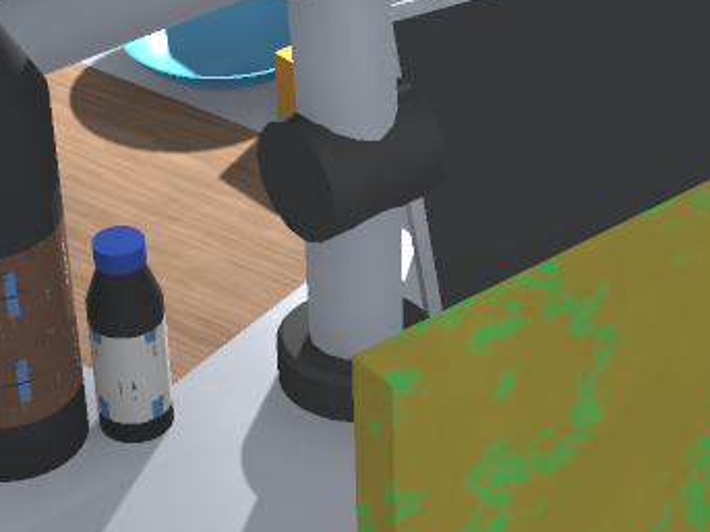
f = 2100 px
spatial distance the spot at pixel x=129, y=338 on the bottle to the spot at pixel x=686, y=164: 0.39m
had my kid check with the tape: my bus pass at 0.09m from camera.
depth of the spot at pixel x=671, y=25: 1.34m
